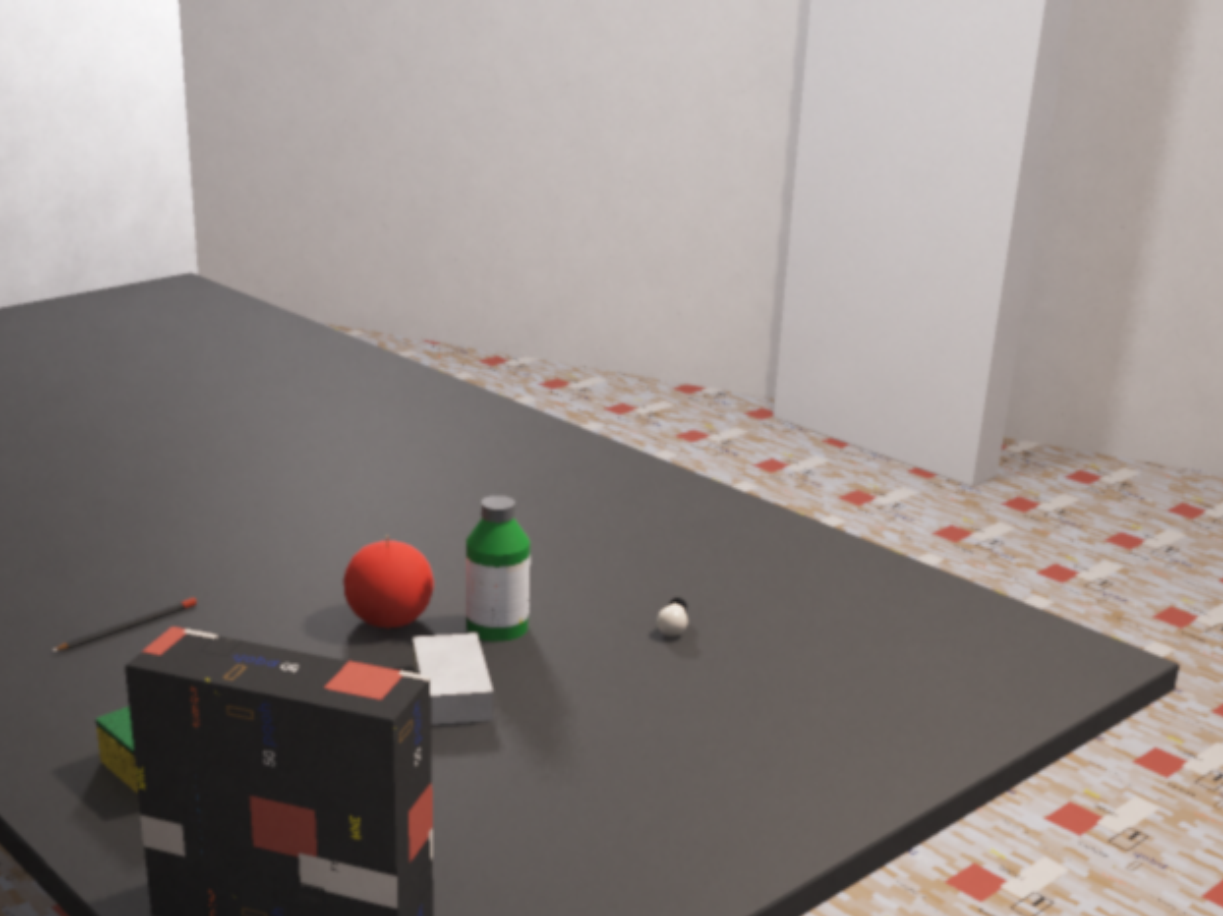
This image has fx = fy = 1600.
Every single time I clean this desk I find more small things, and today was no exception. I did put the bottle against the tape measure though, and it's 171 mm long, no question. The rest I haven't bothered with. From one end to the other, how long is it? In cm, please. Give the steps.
Physical size: about 17.1 cm (given)
No estimate is needed, so the answer is 17.1 cm.
